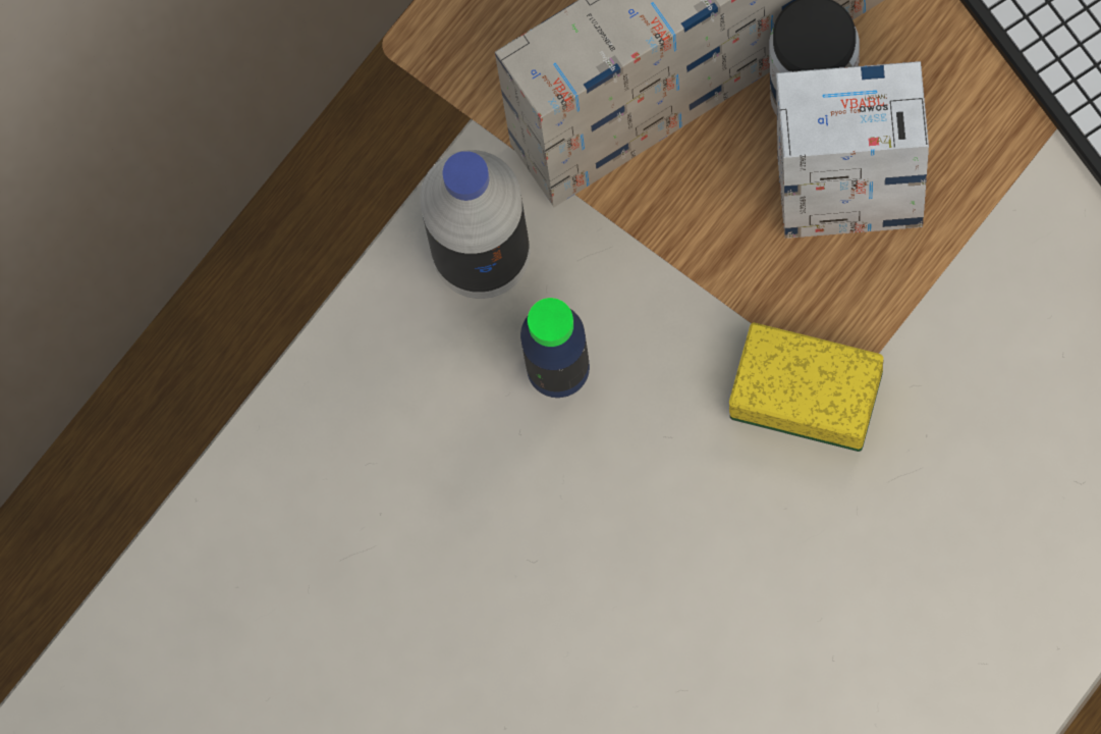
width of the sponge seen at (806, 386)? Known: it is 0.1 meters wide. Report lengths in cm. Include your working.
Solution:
Real size ≈ 10.0 cm (as stated)
So the width is 10.0 cm.
